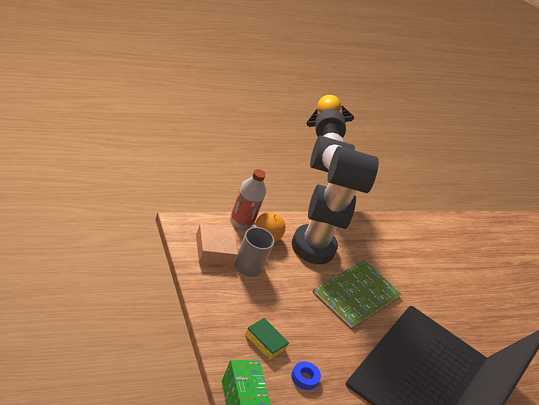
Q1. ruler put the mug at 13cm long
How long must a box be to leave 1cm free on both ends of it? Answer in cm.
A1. 15cm

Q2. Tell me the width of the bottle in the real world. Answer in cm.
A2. about 7cm

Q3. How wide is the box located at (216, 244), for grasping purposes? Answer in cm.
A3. about 10cm

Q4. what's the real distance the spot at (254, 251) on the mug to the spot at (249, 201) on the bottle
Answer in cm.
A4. about 17cm

